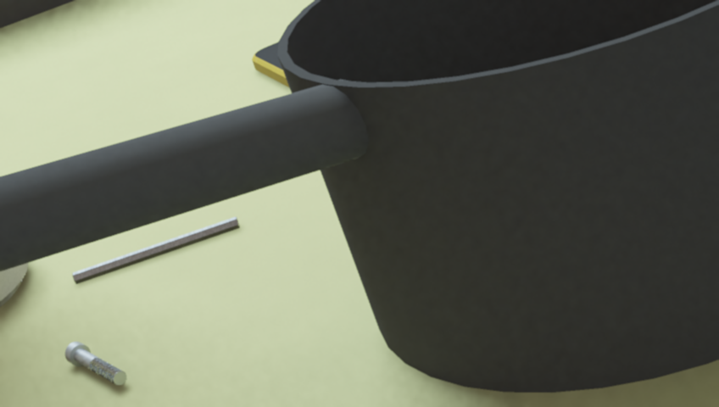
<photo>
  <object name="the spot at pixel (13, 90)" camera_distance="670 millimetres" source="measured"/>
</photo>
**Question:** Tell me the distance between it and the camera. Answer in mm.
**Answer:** You said it's 670 millimetres.

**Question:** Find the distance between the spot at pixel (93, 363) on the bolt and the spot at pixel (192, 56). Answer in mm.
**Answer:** 260 millimetres

